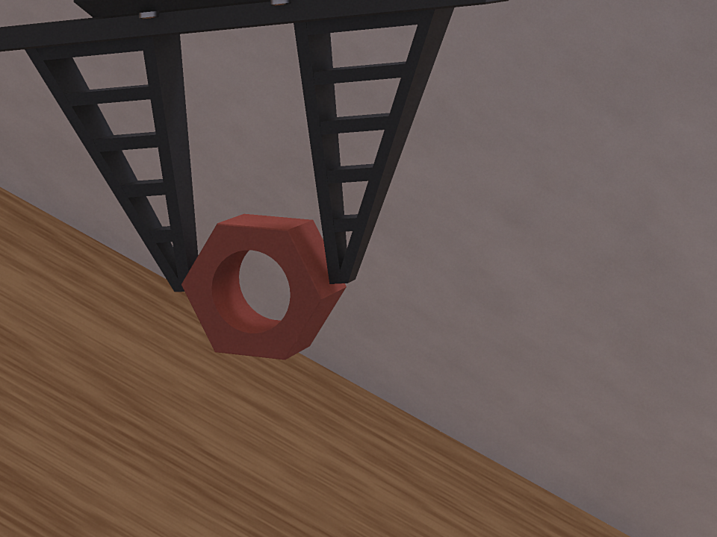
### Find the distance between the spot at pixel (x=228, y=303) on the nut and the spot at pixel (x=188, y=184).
~31 millimeters

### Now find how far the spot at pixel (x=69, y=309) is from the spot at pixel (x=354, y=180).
~1238 millimeters

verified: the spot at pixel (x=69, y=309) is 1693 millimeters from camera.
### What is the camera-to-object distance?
1693 millimeters

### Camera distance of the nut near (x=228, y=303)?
~500 millimeters

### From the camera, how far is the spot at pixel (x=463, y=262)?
~1346 millimeters

